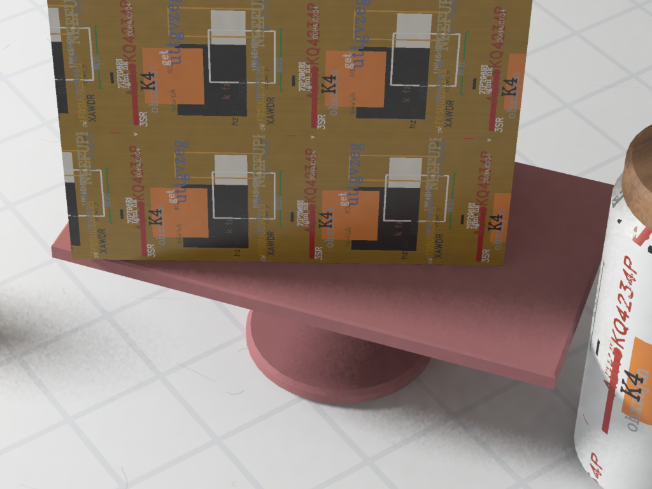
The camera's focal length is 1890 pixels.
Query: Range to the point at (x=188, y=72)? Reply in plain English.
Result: It's about 67.5 cm away.
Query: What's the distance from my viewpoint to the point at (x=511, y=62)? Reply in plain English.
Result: The camera is 67.2 cm from the point at (x=511, y=62).
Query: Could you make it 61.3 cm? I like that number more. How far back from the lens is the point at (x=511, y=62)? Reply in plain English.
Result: It's about 67.2 cm away.
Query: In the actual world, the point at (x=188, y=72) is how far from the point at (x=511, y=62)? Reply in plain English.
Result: It's about 11.5 cm.
